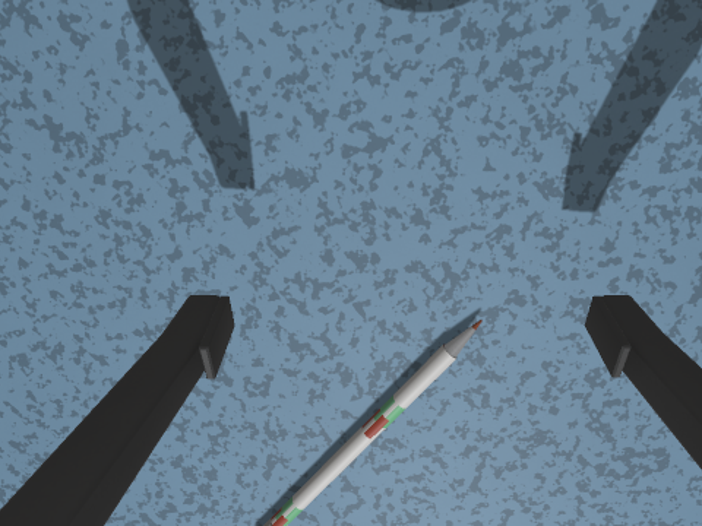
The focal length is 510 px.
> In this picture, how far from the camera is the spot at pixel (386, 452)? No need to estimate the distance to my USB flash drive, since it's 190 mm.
210 mm
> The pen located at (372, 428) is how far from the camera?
199 mm
